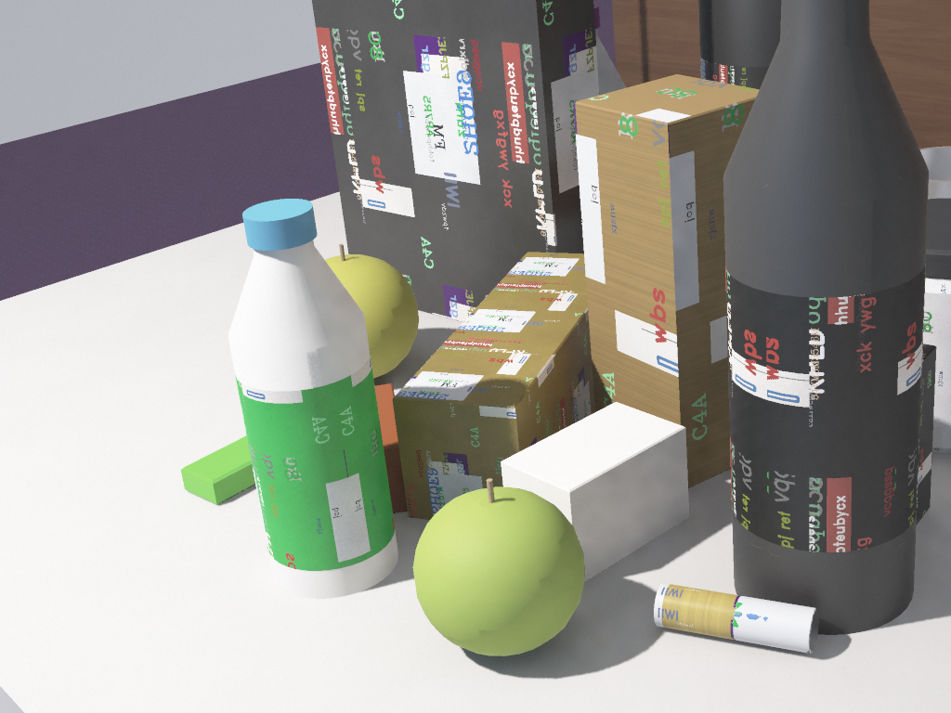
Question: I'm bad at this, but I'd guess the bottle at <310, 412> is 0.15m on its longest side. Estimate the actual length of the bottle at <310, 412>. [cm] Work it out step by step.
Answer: Depth ≈ 60.7 cm
Endpoints: (277, 199), (337, 597)
Span in the image = sqrt((337 - 277)^2 + (597 - 199)^2) = 402 px
Focal length ≈ 1370 px
True span = depth * span in the image / focal length = 60.7 * 402 / 1370 = 17.8 cm
